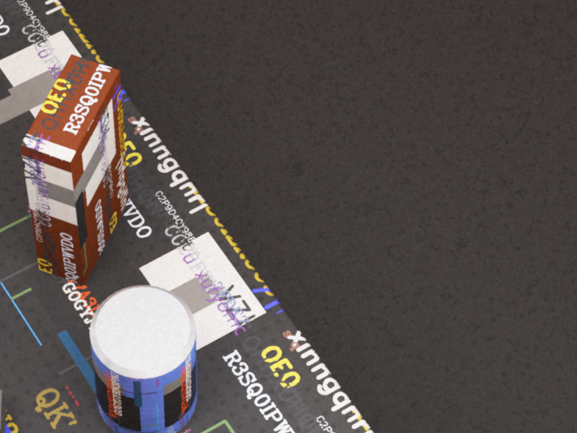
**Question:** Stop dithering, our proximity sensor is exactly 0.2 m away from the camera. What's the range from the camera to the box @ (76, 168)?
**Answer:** Looks like 1.34 m.

